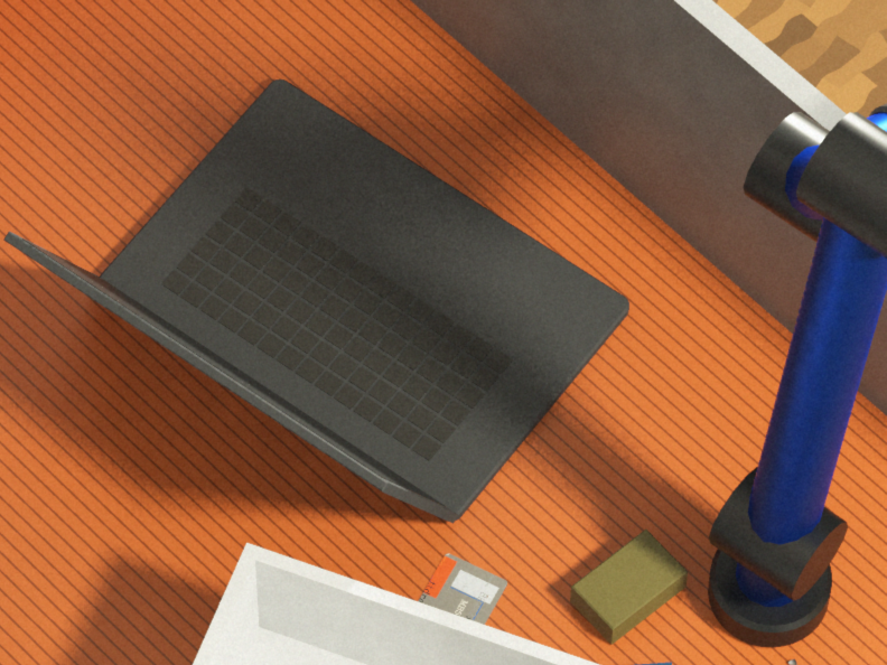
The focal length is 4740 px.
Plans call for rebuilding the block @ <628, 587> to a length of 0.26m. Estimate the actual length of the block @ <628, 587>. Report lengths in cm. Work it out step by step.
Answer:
Distance from the camera ≈ 361.4 cm
Edge pixels: (587, 619), (670, 554)
Apparent span = √((670 - 587)² + (619 - 554)²) = 105 px
Actual span = distance from the camera · apparent span / focal length = 361.4 · 105 / 4740 = 8.0 cm
